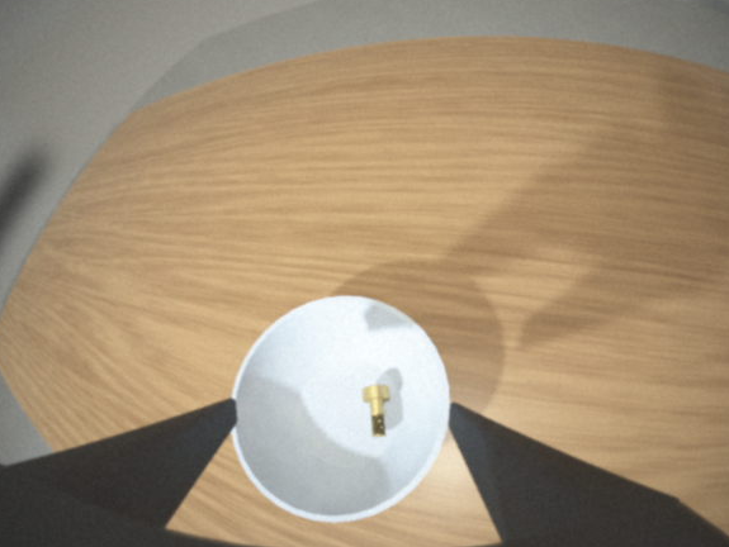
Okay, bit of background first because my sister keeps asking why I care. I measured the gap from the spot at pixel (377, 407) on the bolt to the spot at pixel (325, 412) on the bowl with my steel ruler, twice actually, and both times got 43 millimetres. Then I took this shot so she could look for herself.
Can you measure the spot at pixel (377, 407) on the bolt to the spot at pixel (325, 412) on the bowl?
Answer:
From what you told me, 43 millimetres.
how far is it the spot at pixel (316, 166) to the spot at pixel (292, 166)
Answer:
I get 34 millimetres.
